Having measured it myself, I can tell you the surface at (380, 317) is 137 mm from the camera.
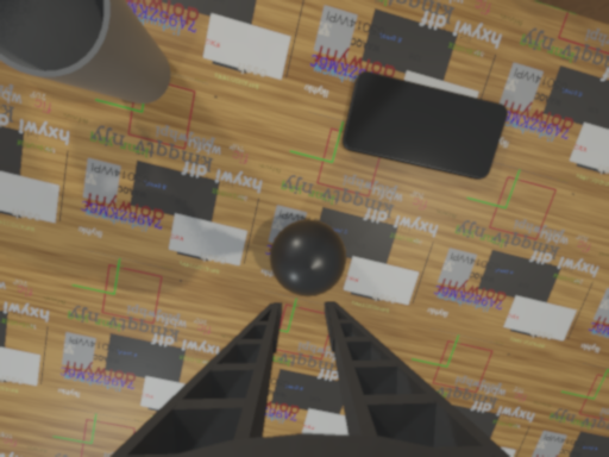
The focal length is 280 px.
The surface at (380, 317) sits 137 mm from the camera.
